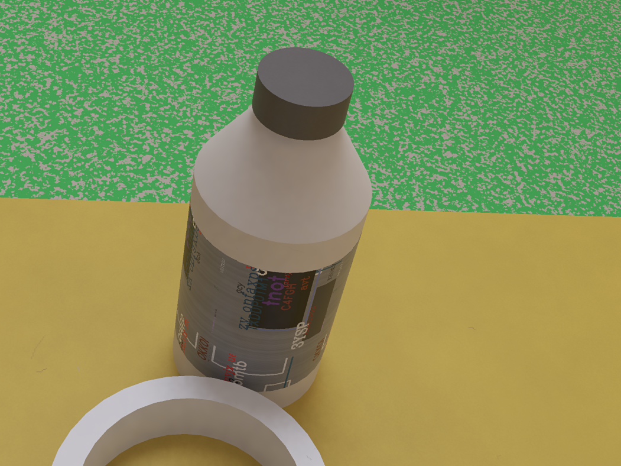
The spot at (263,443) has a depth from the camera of 13.1 inches.
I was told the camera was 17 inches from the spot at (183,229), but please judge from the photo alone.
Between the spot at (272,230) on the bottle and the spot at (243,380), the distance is 3.1 inches.
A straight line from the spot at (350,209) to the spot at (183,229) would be 5.6 inches long.
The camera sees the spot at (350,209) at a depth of 11.7 inches.
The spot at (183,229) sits 16.5 inches from the camera.
